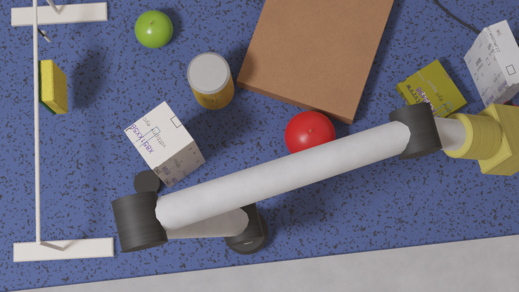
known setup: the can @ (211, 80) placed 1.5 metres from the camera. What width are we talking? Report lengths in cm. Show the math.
Depth ~ 150.0 cm (as stated)
Edges: (191, 88), (230, 73)
Apparent span = sqrt((230 - 191)**2 + (88 - 73)**2) = 42 px
Focal length ~ 980 px
Actual span = depth * apparent span / focal length = 150.0 * 42 / 980 = 6.4 cm
